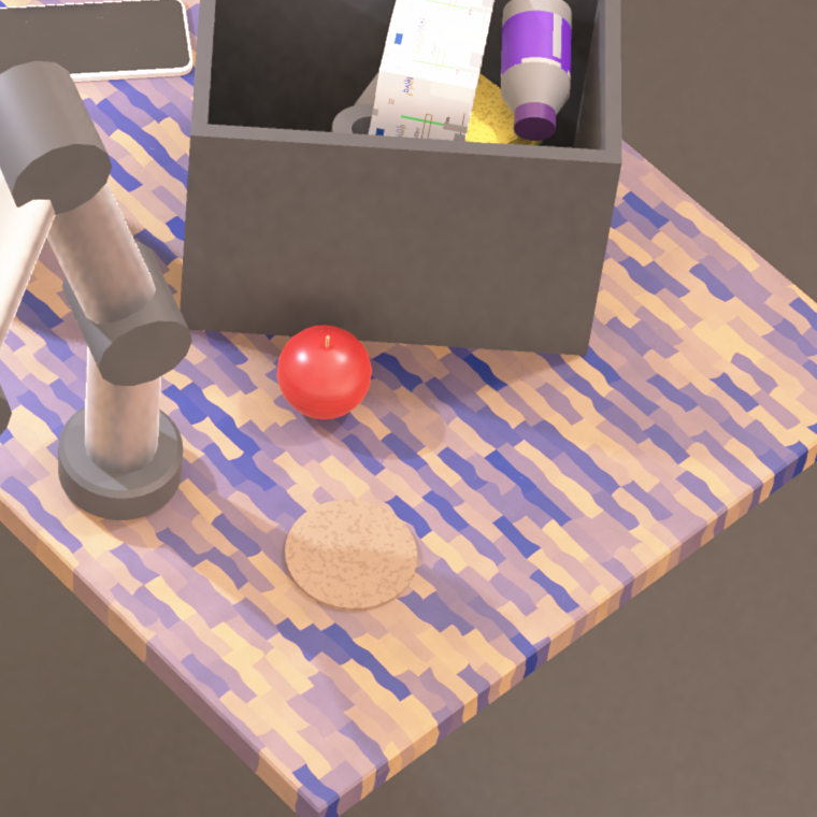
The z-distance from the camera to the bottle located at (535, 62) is 3.11 m.
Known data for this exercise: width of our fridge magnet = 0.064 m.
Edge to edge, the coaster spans 0.09 m.
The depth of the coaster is 3.08 m.
